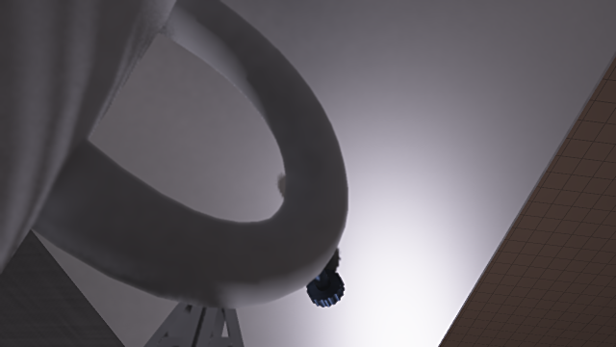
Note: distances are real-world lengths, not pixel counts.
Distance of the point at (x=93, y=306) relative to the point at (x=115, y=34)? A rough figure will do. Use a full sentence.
Between the point at (x=115, y=34) and the point at (x=93, y=306), the distance is 16 cm.

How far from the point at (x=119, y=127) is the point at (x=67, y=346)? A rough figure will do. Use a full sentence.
The segment joining the point at (x=67, y=346) and the point at (x=119, y=127) has a length of 13 cm.

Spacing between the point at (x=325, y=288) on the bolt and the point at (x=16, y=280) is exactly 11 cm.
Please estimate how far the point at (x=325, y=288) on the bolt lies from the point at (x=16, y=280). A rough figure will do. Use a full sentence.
The Euclidean distance from the point at (x=325, y=288) on the bolt to the point at (x=16, y=280) measures 11 cm.

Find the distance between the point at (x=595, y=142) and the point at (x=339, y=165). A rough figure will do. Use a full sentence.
Between the point at (x=595, y=142) and the point at (x=339, y=165), the distance is 111 cm.

